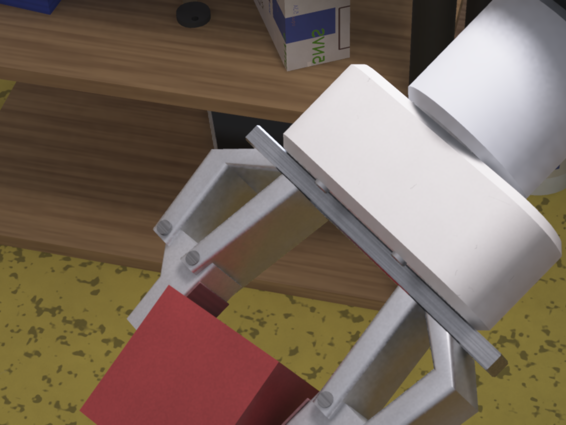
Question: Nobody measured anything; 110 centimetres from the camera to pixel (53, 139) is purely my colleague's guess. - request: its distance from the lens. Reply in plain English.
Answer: The distance from the camera to pixel (53, 139) is 95 centimetres.

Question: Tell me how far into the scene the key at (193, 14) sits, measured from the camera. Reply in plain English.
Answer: Seen from the camera, the key at (193, 14) lies at a depth of 80.5 centimetres.

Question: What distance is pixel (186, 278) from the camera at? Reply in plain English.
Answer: The depth of pixel (186, 278) is 42.1 centimetres.

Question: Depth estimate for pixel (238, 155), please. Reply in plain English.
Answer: The camera sees pixel (238, 155) at a depth of 42.7 centimetres.

